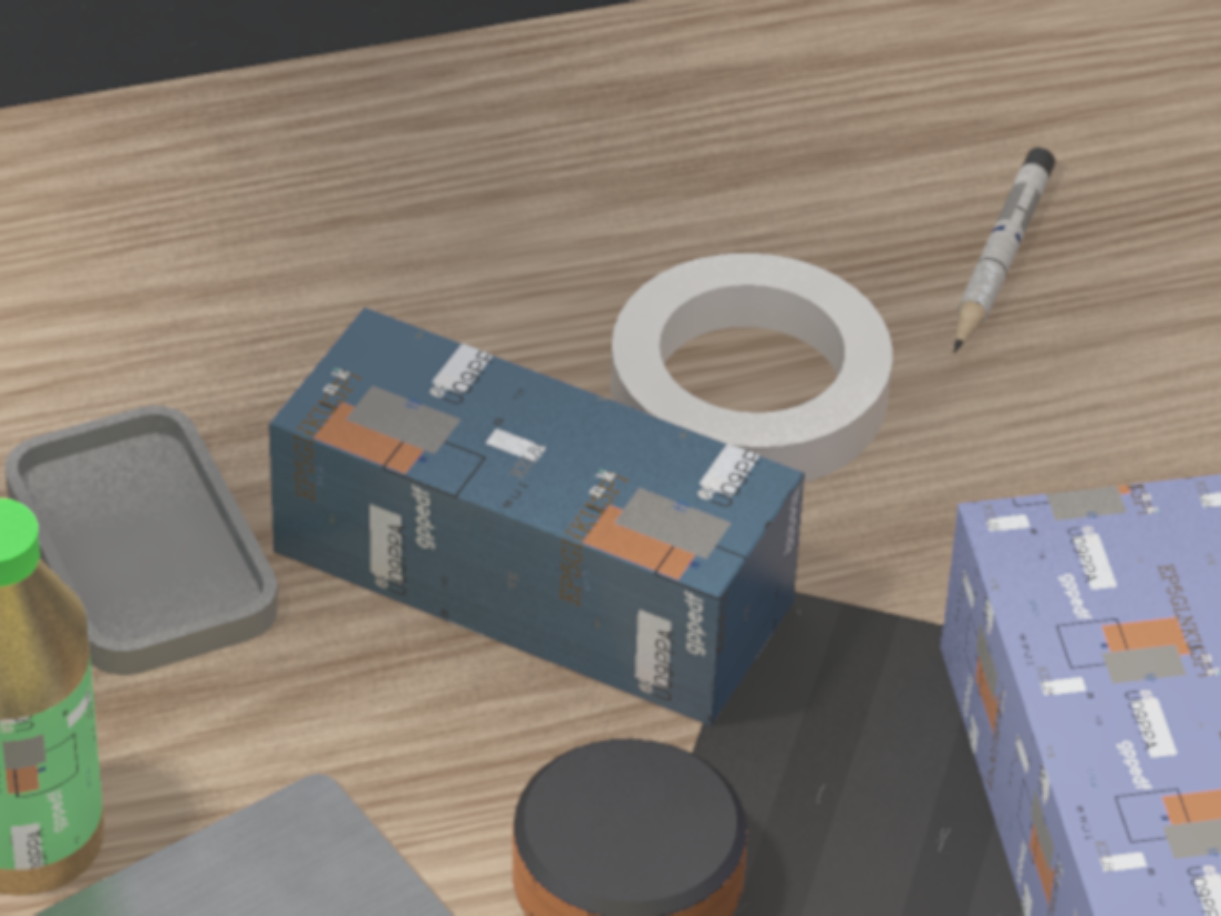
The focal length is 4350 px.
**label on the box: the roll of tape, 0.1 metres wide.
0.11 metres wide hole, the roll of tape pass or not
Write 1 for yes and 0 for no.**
1

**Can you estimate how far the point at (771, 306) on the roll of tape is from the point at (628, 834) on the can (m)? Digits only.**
0.27

